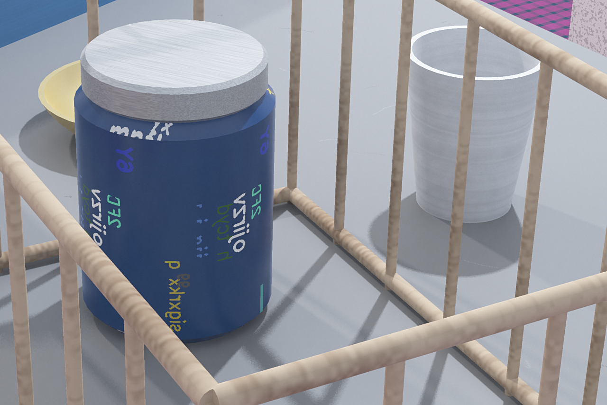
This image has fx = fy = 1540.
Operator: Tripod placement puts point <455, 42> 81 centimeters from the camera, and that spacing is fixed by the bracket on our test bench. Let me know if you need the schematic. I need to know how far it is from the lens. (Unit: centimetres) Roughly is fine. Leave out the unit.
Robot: 81
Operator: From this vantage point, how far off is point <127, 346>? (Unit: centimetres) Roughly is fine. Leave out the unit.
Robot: 42
